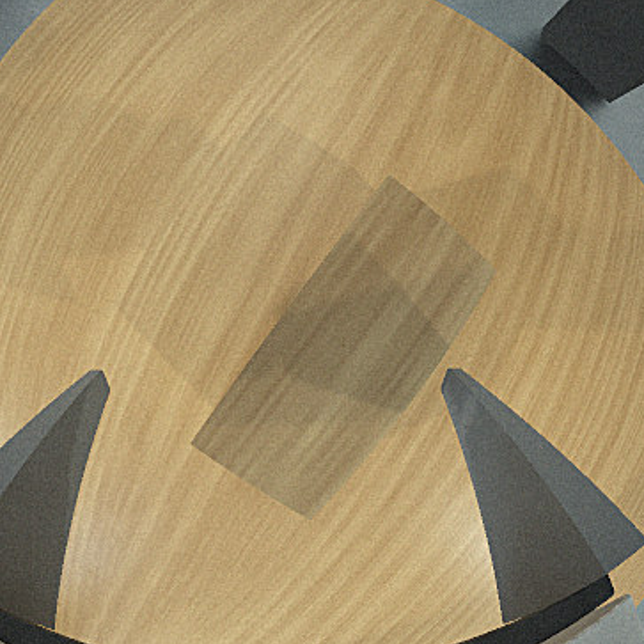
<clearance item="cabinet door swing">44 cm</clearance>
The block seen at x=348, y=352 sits 9 cm from the camera.
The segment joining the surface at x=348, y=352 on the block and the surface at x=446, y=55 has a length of 17 cm.
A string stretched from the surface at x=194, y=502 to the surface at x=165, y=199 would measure 13 cm.
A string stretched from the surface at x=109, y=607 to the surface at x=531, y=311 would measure 28 cm.
